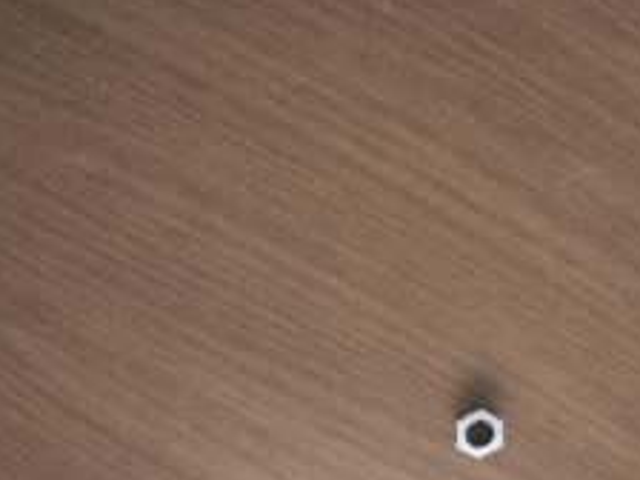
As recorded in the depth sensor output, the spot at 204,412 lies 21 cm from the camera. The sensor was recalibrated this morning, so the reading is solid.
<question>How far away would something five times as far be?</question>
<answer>105 cm</answer>
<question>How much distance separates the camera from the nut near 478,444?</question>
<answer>19.4 cm</answer>
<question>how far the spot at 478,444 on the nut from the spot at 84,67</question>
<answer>19.4 cm</answer>
